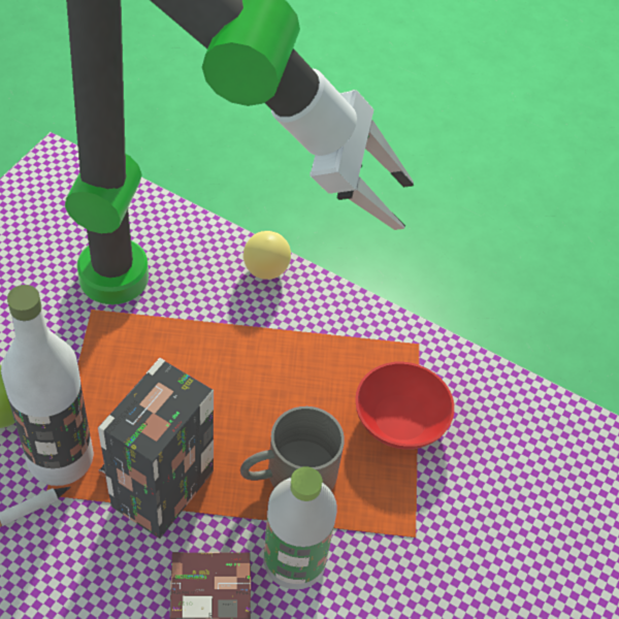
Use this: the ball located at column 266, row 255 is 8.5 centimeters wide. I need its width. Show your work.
Real size ≈ 8.5 cm (given)
There's nothing to calculate: the width is 8.5 cm.
